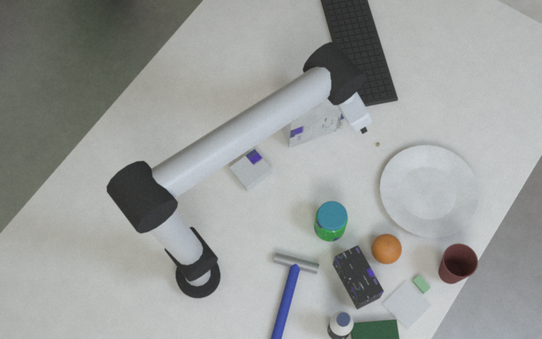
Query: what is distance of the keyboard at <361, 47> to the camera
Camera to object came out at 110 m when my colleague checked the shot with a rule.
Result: It looks closer to 2.08 m, so I'd double-check that 110 m.
